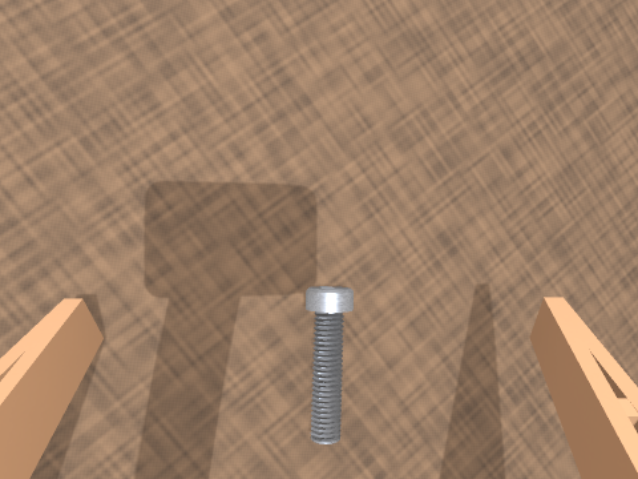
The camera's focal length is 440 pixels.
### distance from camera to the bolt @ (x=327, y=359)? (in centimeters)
11

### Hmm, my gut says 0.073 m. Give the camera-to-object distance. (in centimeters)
11

